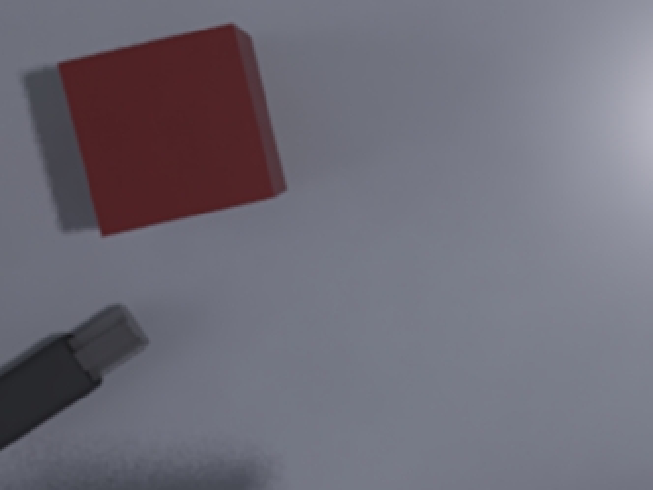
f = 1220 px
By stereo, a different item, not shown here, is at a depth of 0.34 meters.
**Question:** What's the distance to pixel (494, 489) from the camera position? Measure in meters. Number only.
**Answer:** 0.305

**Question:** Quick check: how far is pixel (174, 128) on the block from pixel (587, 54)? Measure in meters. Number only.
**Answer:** 0.104

